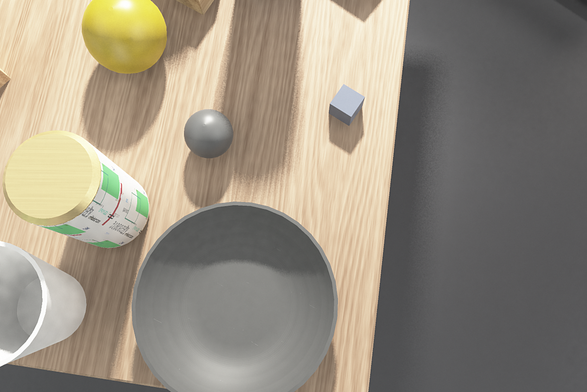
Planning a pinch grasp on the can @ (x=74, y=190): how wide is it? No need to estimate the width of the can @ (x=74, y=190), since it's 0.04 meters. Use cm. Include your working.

True size = 4.0 cm (from the question)
So the width is 4.0 cm.
